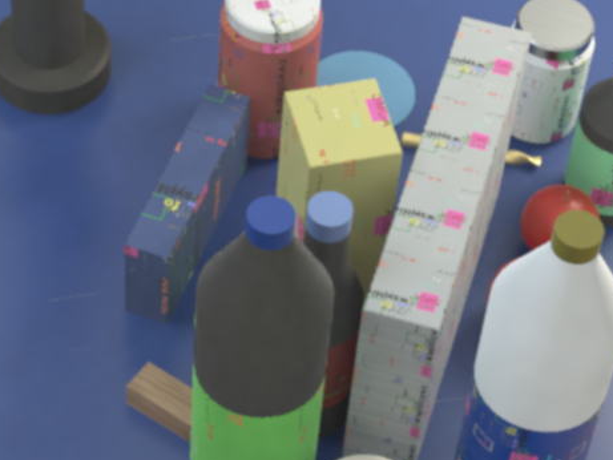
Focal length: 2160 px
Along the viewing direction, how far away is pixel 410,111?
1.79 m
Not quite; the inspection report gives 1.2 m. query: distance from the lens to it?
1.2 m
